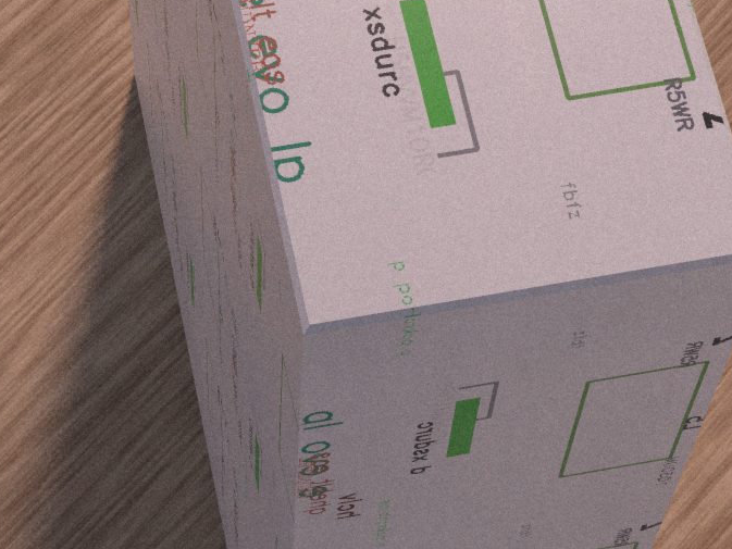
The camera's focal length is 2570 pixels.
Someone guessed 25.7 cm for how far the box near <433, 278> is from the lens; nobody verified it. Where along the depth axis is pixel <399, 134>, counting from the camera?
I'd estimate 29.6 cm.

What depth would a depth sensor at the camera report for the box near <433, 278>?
That's 28.7 cm.

